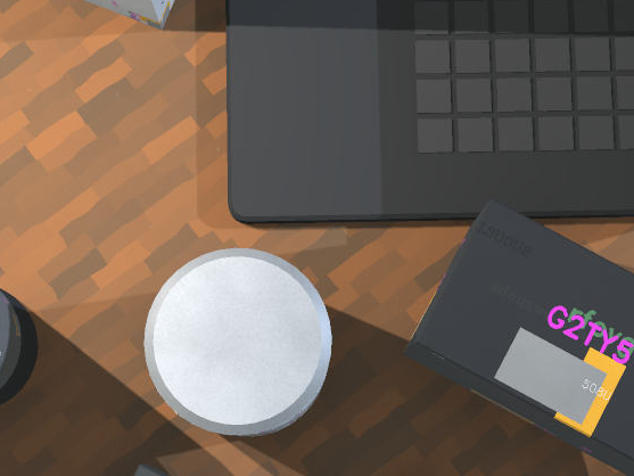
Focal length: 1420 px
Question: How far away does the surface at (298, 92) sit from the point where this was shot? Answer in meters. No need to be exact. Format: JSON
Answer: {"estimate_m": 0.67}

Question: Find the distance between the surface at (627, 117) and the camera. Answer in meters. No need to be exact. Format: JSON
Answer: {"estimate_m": 0.67}

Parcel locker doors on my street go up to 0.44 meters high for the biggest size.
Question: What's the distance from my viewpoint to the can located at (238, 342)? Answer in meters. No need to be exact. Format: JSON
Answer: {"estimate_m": 0.56}

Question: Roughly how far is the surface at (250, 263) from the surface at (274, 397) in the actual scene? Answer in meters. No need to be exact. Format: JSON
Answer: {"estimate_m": 0.05}

